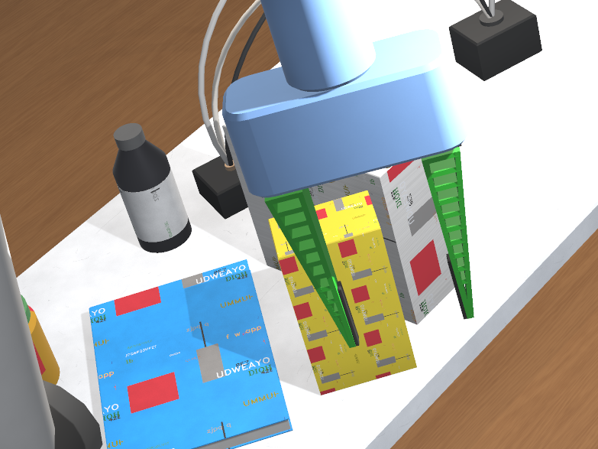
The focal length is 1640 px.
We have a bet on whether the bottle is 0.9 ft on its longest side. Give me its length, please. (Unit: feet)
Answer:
~0.5 ft
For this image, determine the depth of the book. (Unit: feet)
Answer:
~5.1 ft
